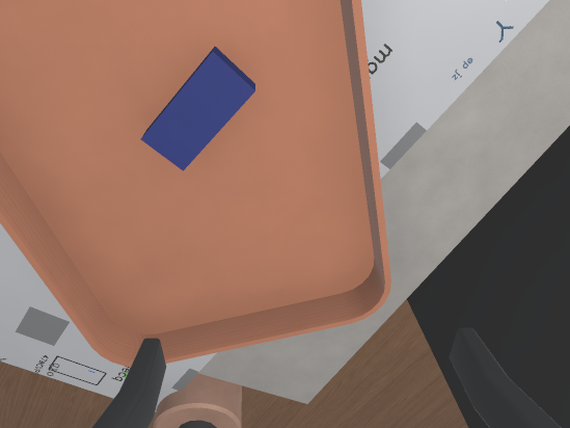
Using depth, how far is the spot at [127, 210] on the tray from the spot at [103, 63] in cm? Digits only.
10.1
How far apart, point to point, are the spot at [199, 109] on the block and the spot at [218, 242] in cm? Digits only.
11.1
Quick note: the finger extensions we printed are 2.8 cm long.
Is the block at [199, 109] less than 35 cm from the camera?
yes
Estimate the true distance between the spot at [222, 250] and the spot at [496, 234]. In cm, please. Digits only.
53.1
